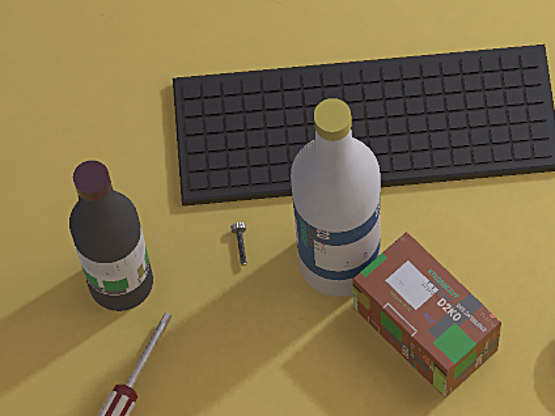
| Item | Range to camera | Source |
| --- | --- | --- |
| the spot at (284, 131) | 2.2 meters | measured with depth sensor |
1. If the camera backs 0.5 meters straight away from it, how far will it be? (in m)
2.7 meters
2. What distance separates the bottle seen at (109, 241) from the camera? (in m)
2.01 meters
